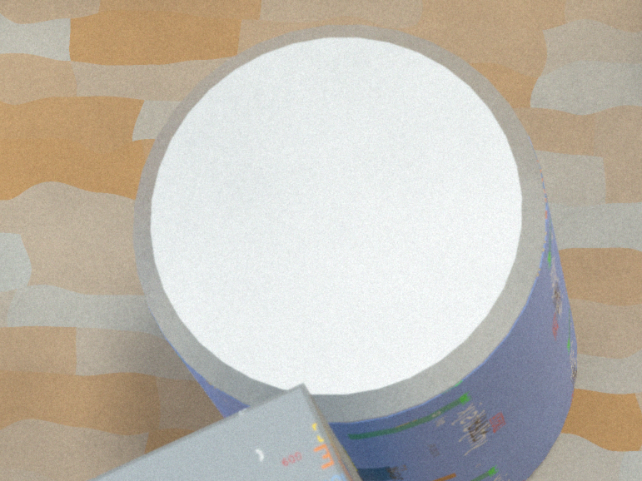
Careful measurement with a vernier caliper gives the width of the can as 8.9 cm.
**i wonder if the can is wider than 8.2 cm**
yes

